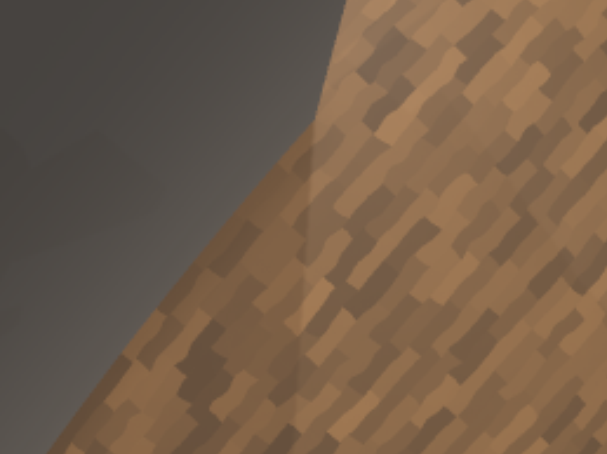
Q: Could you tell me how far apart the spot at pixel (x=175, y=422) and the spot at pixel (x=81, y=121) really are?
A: 71.6 cm
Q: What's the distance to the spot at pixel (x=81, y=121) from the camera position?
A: 13.8 cm
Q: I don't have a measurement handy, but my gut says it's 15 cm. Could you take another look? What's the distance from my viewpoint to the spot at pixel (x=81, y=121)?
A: 13.8 cm
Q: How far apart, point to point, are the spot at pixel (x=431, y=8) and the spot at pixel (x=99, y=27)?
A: 73.6 cm
